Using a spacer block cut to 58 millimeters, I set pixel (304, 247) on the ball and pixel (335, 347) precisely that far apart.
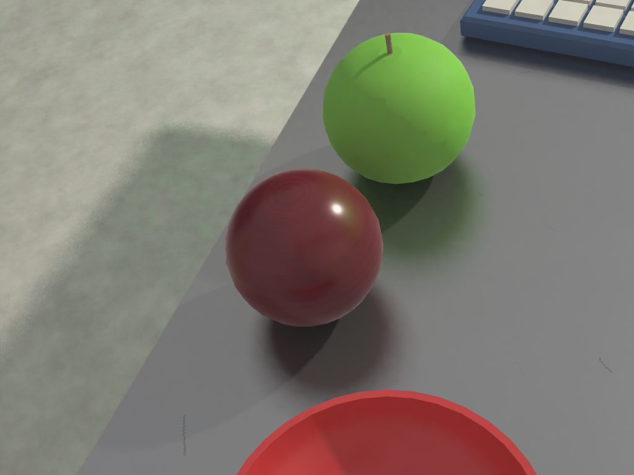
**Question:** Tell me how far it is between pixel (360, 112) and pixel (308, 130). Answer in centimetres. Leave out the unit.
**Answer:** 8.4

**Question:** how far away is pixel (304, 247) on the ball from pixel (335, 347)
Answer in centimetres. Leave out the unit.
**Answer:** 5.8

